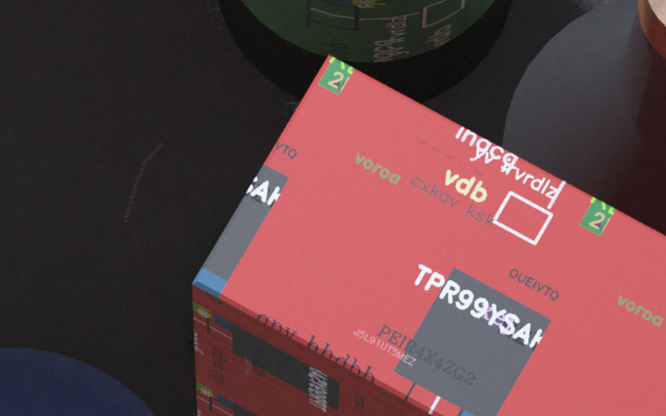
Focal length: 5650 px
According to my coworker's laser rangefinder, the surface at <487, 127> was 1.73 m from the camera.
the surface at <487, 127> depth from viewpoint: 1.73 m
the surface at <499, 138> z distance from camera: 1.73 m
